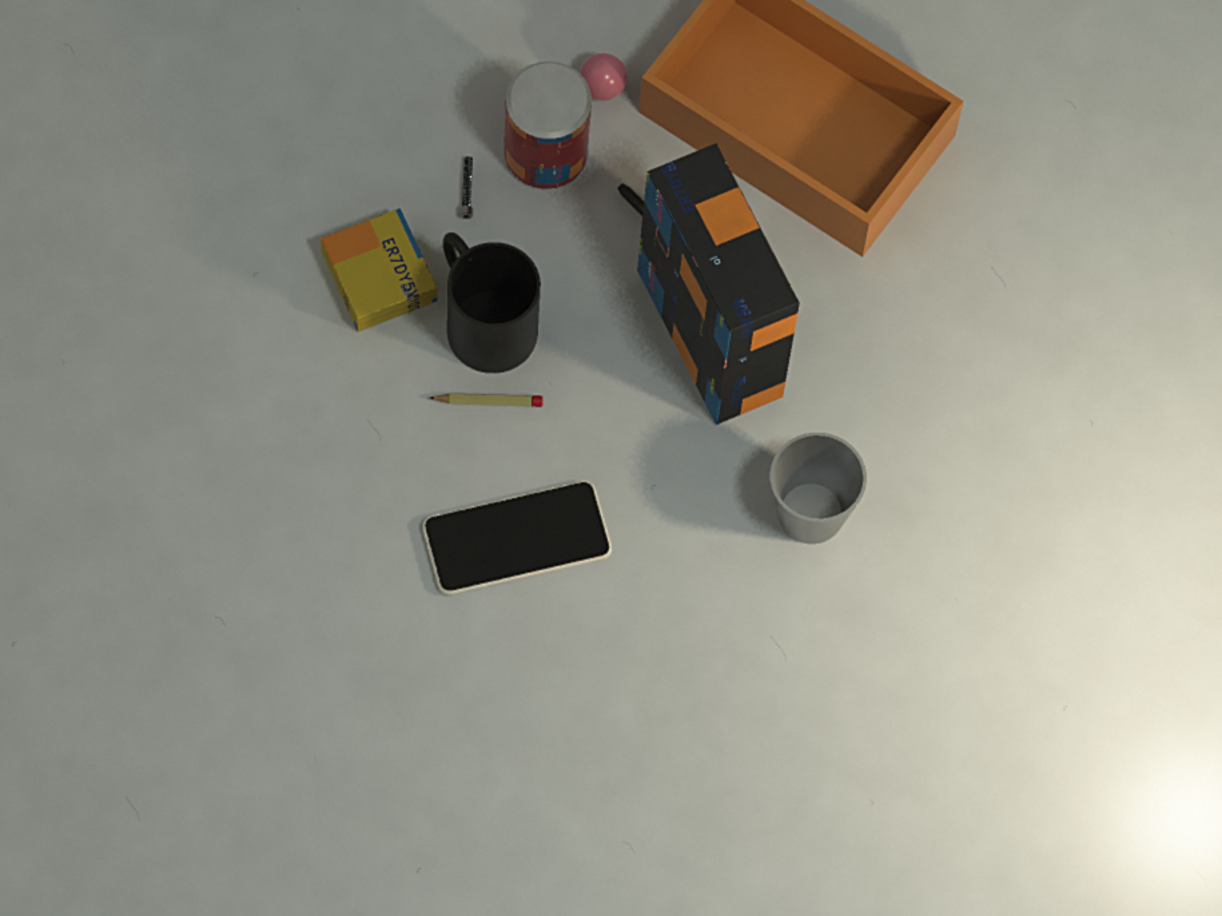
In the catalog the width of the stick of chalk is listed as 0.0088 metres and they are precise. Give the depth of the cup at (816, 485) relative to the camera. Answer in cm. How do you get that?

Real size ≈ 8.1 cm
Opposite edges: (772, 488), (864, 488)
Size in the image = 864 - 772 = 92 px
Focal length ≈ 4870 px
Depth = focal length · real size / size in the image = 4870 · 8.1 / 92 = 428.8 cm
